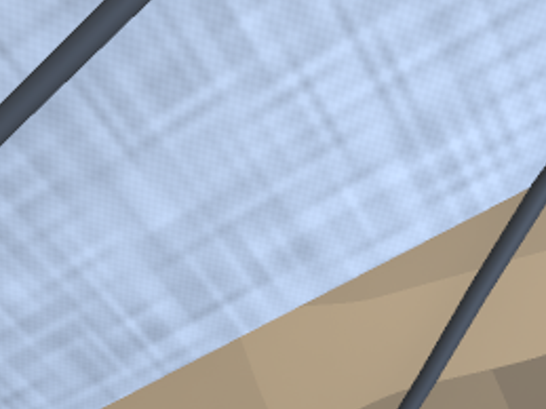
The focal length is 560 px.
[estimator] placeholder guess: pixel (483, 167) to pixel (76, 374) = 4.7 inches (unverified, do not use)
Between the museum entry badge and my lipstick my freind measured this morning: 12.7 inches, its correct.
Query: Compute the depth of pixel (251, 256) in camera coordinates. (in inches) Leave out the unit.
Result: 4.9
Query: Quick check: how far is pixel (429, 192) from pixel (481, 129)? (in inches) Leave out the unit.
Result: 0.6
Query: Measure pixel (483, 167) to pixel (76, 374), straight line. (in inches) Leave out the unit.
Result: 4.2
